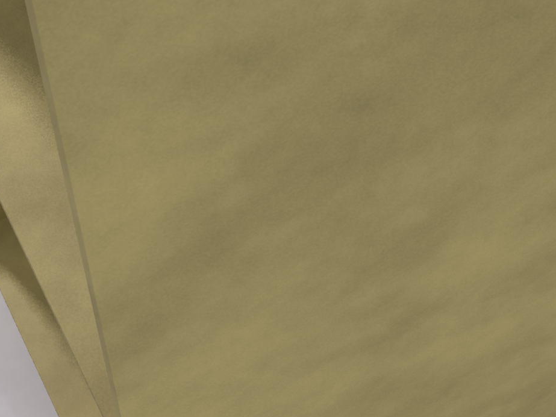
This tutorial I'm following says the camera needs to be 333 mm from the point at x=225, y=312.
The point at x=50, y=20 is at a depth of 302 mm.
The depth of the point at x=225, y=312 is 464 mm.
